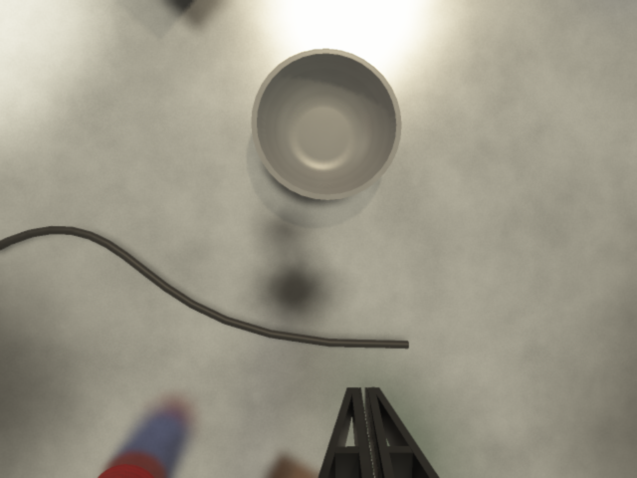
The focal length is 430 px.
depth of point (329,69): 9.8 inches
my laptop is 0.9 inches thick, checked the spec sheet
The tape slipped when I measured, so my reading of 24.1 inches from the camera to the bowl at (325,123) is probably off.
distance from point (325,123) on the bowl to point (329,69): 1.2 inches
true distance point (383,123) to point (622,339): 8.4 inches
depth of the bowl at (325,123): 10.3 inches
